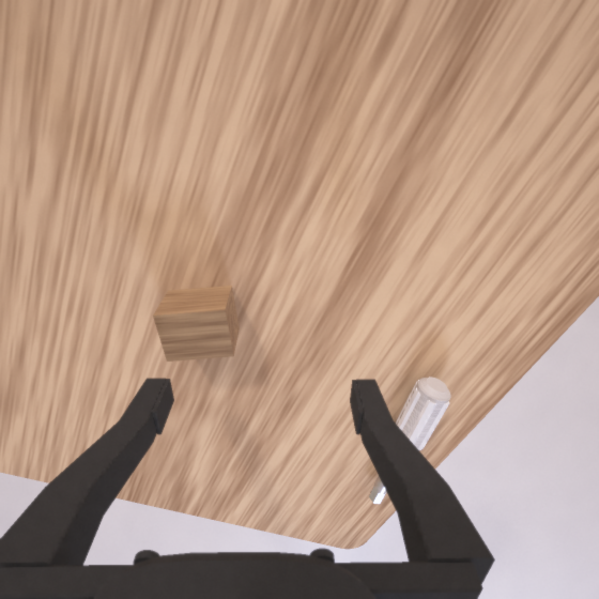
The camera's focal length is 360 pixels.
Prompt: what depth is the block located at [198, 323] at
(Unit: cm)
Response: 14.1

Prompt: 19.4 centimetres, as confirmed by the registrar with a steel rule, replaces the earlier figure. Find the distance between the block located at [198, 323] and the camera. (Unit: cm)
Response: 19.4

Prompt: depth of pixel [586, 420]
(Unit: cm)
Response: 28.3

